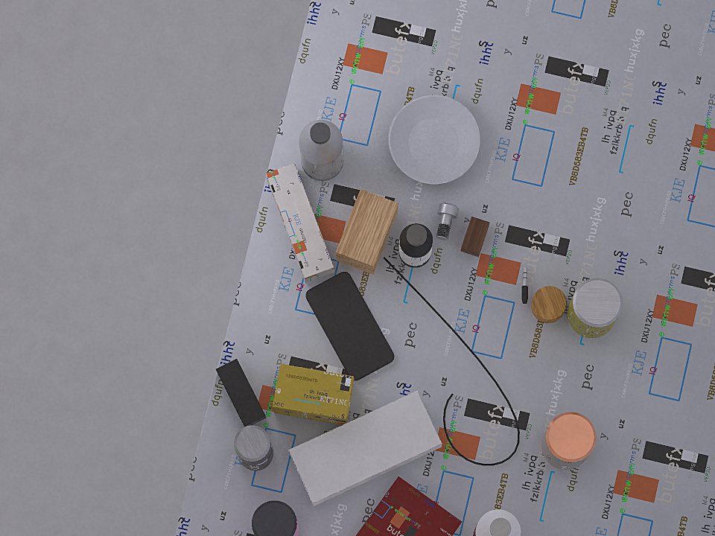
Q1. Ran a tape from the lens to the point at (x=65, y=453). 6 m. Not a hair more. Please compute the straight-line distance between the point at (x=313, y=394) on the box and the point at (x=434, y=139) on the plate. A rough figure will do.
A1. 0.6 m

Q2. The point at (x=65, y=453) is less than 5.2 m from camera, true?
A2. no

